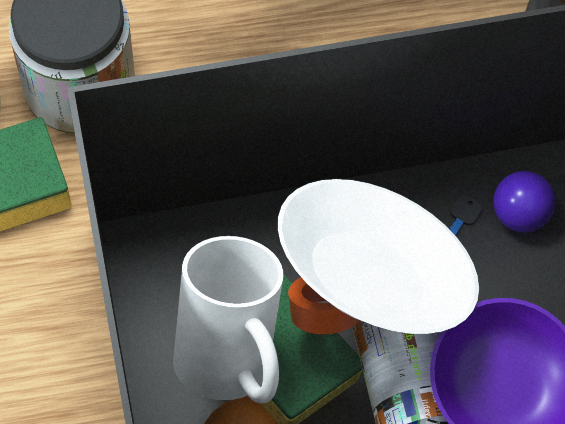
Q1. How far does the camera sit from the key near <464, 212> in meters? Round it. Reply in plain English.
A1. 1.19 m.

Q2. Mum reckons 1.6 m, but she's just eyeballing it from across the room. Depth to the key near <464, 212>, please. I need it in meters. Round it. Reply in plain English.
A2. About 1.19 m.

